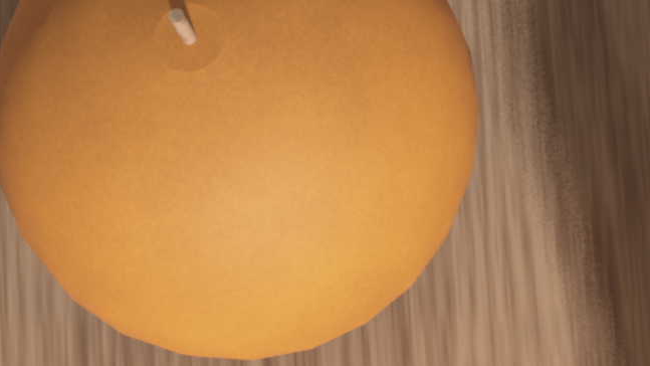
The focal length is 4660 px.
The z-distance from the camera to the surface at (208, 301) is 0.776 meters.
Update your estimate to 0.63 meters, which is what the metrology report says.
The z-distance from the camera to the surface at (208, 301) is 0.63 meters.
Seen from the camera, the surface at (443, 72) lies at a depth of 0.635 meters.
